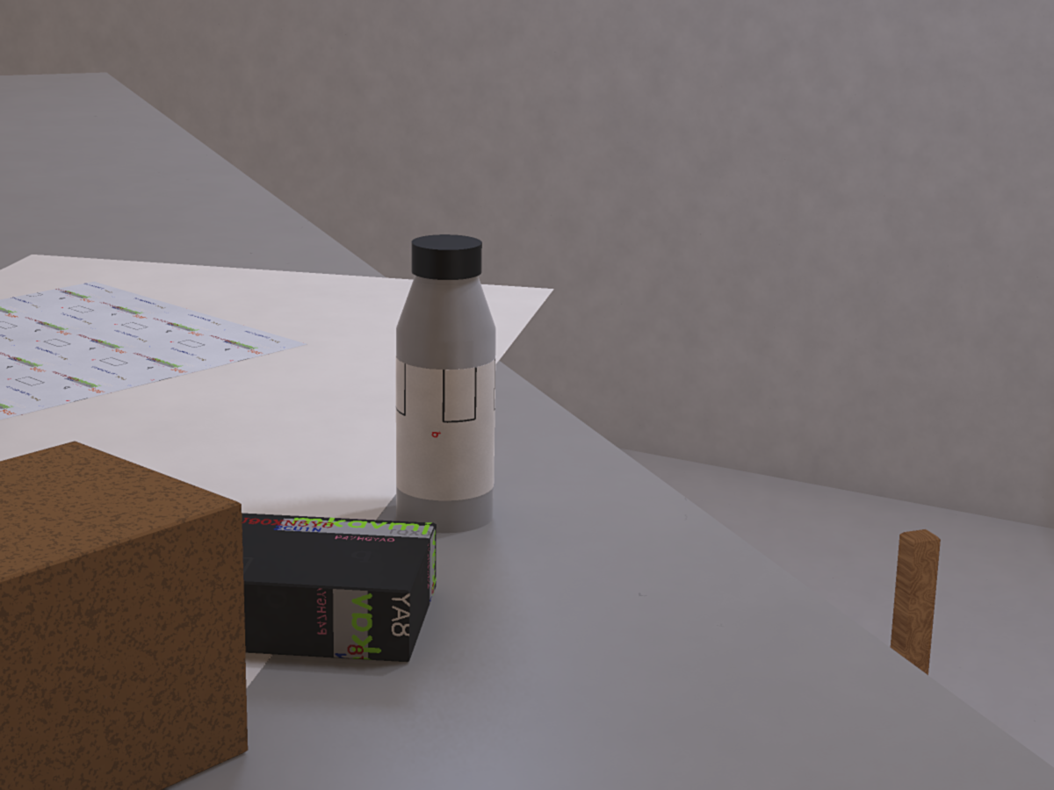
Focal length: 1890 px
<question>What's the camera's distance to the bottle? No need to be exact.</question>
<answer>around 80 centimeters</answer>
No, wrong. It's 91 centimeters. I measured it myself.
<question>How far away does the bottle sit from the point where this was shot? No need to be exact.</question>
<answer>91 centimeters</answer>
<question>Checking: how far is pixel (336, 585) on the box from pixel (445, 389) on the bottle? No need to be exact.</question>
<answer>around 16 centimeters</answer>
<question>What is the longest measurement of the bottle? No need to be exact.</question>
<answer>around 15 centimeters</answer>
